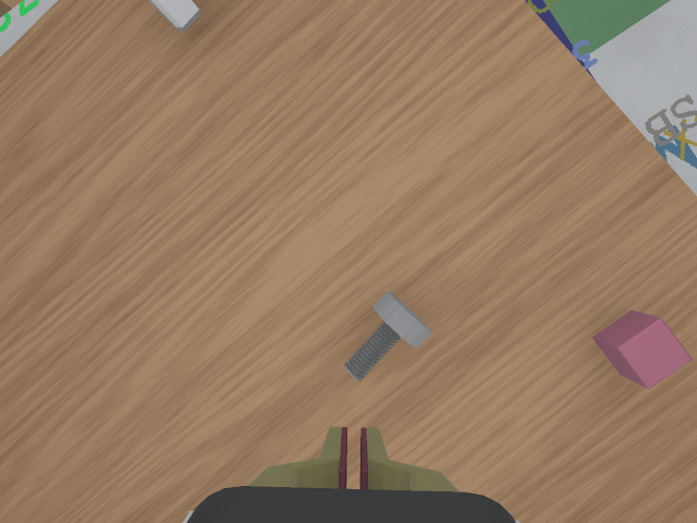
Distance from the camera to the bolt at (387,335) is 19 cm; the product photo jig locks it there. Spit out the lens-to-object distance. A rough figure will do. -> The camera sees the bolt at (387,335) at a depth of 19 cm.
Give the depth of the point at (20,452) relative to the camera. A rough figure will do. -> Relative to the camera, the point at (20,452) sits at a depth of 22 cm.
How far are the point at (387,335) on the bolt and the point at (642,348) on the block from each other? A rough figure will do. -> The point at (387,335) on the bolt and the point at (642,348) on the block are 11 cm apart.
